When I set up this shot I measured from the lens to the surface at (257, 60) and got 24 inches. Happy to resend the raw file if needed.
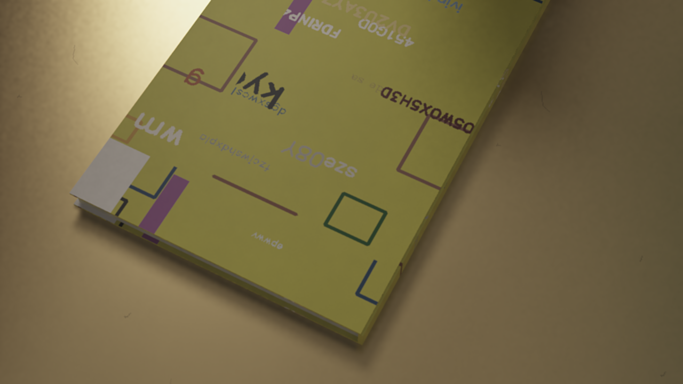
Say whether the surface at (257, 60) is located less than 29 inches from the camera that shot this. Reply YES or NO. YES
